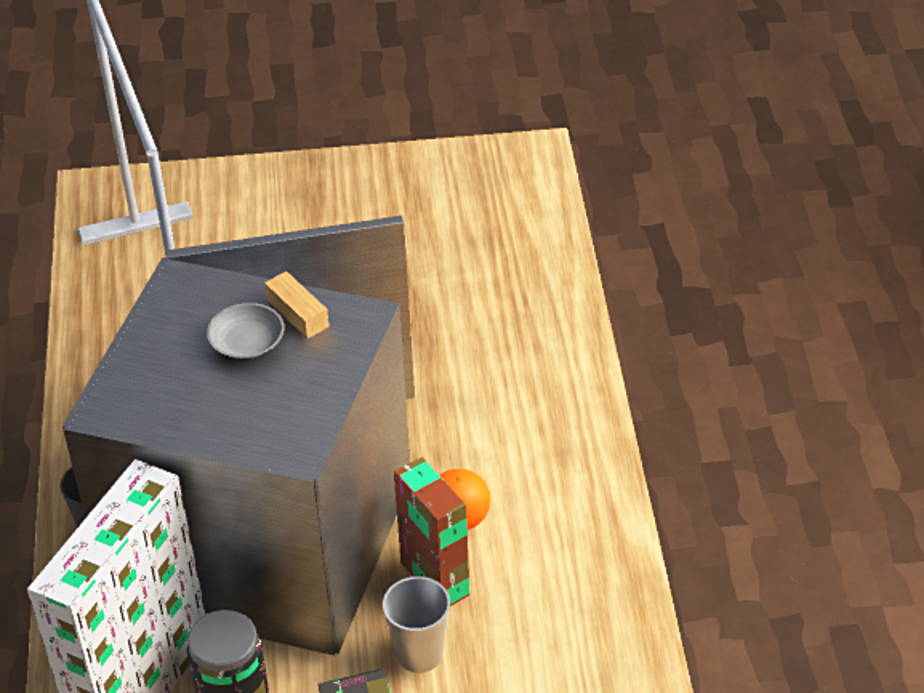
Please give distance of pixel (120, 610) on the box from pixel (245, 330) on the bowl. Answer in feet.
About 1.1 ft, straight-line.

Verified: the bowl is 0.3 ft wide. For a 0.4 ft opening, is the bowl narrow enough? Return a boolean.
True

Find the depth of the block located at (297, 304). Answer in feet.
Depth: 7.9 ft.

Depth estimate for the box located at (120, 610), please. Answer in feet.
The camera is 7.4 ft from the box located at (120, 610).

